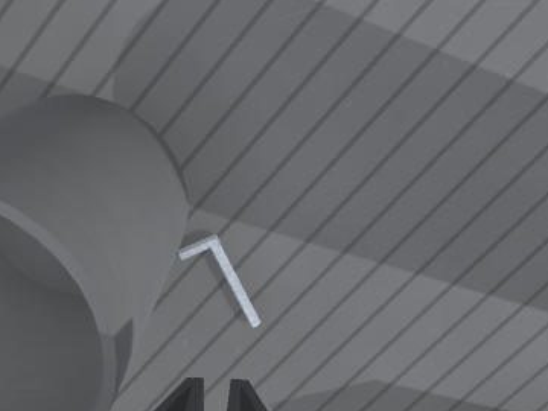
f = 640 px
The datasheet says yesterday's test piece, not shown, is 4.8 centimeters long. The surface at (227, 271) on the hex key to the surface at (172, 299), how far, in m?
0.028 m

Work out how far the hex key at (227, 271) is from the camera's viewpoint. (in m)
0.256 m

